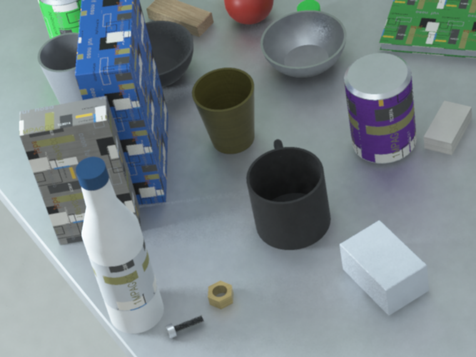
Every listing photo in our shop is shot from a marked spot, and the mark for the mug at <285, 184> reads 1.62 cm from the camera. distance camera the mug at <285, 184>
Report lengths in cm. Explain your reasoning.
1.62 cm can't be right, so I'll go by the picture.
Physical size ~ 12.5 cm
Endpoints: (279, 139), (296, 249)
Size in the image = sqrt((296 - 279)**2 + (249 - 139)**2) = 111 px
Focal length ~ 1460 px
Depth = focal length * physical size / size in the image = 1460 * 12.5 / 111 = 164.4 cm
